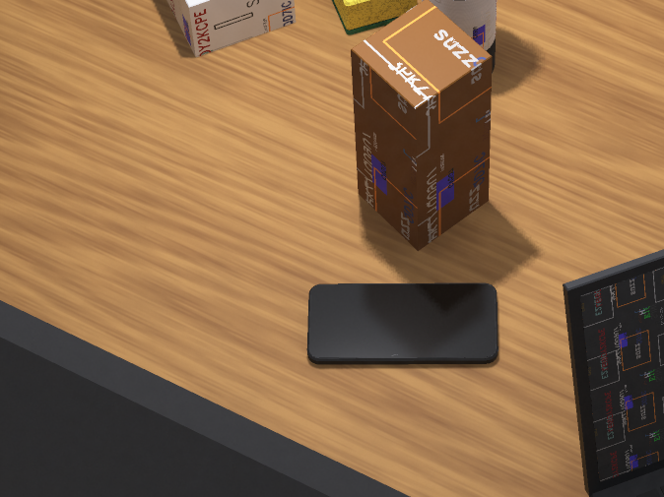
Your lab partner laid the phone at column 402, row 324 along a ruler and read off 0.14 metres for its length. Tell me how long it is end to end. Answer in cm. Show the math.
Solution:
Actual size ~ 14.0 cm (given)
Answer: 14.0 cm
